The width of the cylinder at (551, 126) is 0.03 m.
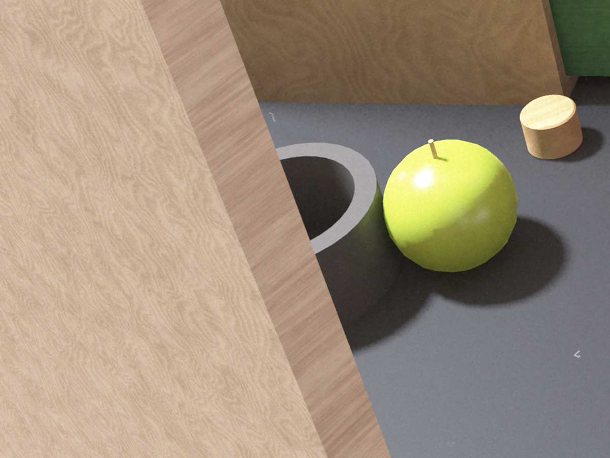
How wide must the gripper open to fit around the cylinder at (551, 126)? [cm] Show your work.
Actual size = 3.0 cm, as given
No estimate is needed, so the answer is 3.0 cm.
